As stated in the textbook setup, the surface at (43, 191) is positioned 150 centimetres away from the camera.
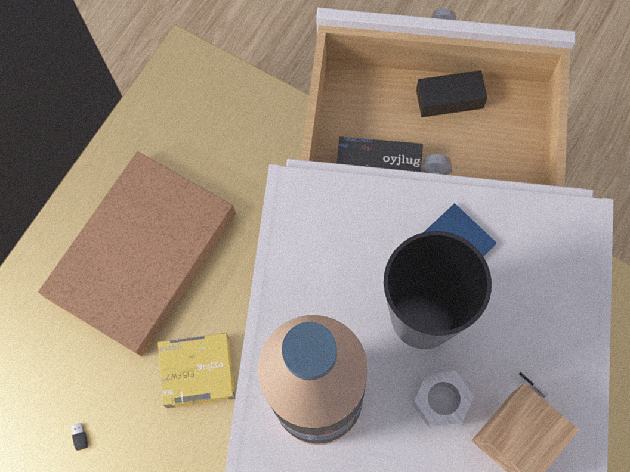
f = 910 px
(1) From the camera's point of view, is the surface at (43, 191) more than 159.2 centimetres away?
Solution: No.
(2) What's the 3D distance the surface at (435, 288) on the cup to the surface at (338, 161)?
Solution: Roughly 21 centimetres.
